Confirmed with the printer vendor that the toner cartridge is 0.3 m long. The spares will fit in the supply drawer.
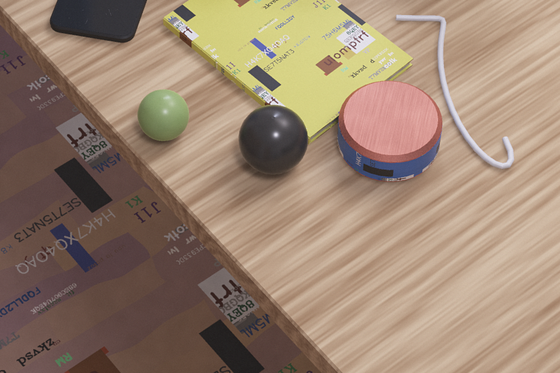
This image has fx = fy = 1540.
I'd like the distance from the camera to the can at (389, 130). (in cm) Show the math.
Physical span ~ 8.4 cm
Edge pixels: (337, 125), (440, 136)
Span in the image = sqrt((440 - 337)**2 + (136 - 125)**2) = 104 px
Distance from the camera = focal length * physical span / span in the image = 1540 * 8.4 / 104 = 124.4 cm
